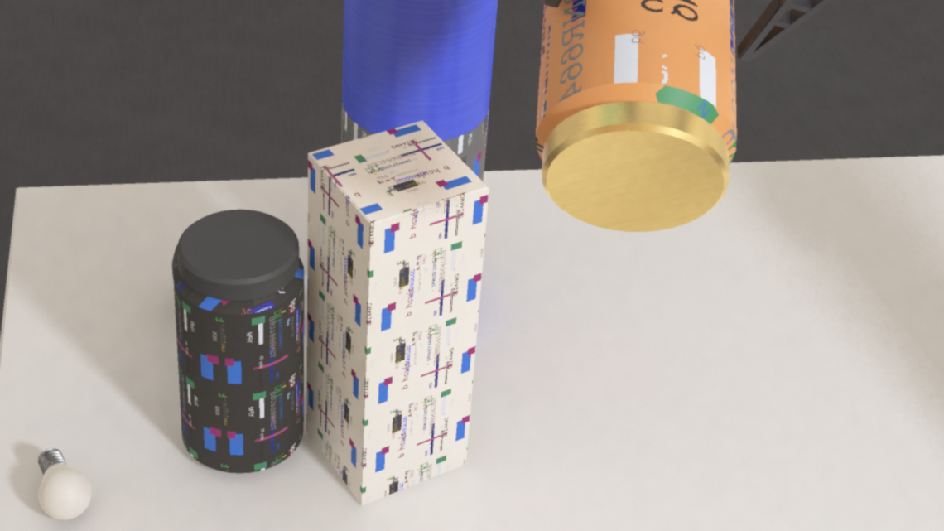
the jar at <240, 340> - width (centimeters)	6.9
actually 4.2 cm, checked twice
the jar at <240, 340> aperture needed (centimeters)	4.2
